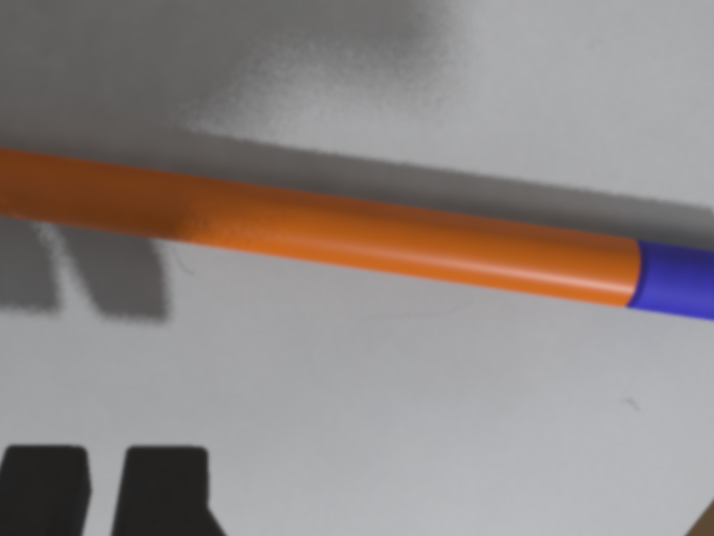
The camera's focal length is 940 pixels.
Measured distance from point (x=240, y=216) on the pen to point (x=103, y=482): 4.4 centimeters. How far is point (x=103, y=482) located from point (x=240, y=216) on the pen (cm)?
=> 4.4
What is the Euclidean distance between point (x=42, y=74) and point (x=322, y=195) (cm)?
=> 3.5
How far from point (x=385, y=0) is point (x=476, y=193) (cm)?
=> 2.4
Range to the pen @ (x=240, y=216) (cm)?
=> 10.2
